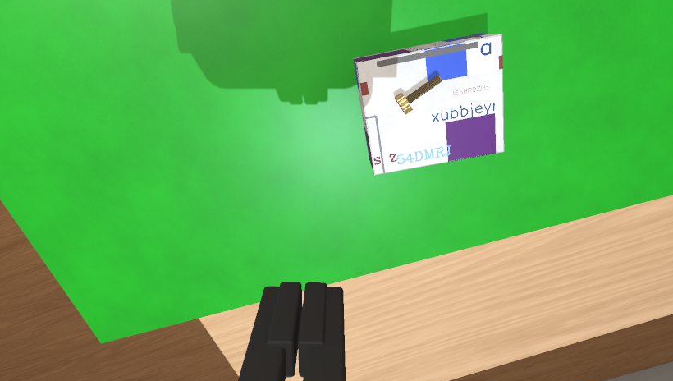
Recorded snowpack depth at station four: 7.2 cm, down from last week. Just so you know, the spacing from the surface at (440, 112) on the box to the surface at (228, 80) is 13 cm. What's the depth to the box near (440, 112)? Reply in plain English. The depth is 21.6 cm.
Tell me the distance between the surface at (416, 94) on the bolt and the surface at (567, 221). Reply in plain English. I get 16.6 cm.
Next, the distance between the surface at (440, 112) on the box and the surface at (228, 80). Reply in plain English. I get 13 cm.
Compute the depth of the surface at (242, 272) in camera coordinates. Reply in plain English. The depth is 29.5 cm.
